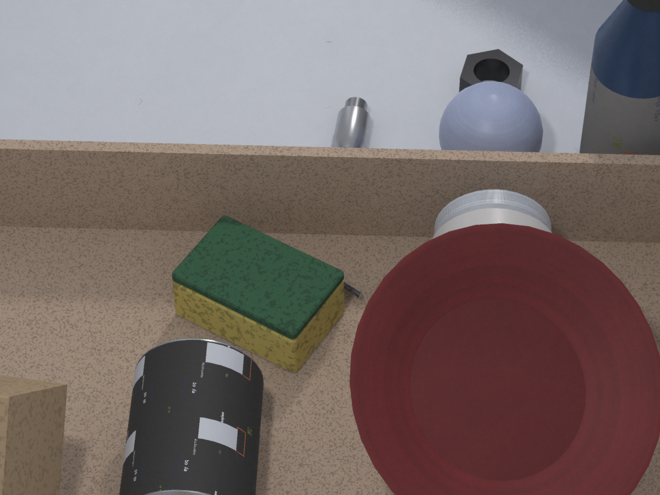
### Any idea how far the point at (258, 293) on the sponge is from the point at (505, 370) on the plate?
161 millimeters

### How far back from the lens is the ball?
1234 millimeters

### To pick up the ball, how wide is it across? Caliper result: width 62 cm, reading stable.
62 cm can't be right. It looks like about 62 millimeters.

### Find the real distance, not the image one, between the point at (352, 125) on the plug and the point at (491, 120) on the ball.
102 millimeters

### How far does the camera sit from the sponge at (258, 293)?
1171 millimeters

